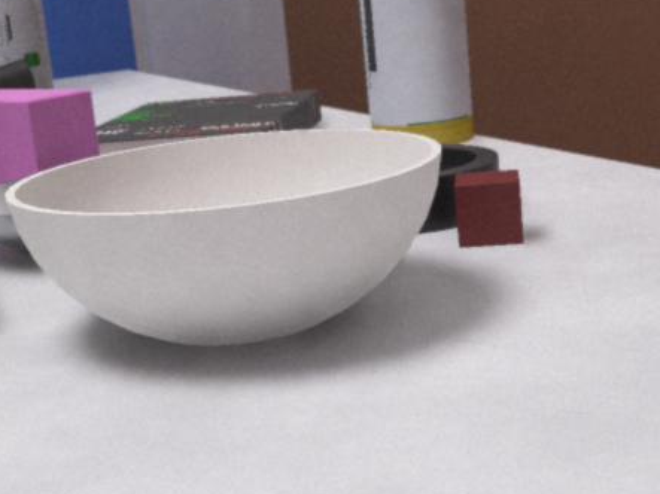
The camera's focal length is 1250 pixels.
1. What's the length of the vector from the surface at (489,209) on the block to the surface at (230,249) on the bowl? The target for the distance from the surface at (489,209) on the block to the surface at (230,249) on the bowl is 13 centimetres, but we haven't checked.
Around 16.9 centimetres
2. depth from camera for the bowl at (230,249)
Around 36.2 centimetres
